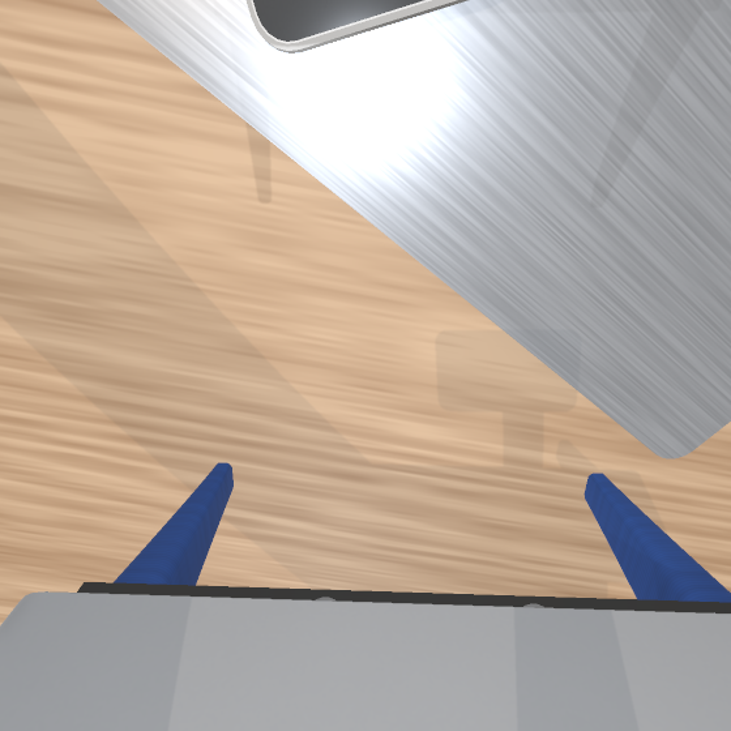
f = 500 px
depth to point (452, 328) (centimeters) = 18.2
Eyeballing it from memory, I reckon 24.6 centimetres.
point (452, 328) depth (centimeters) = 18.2
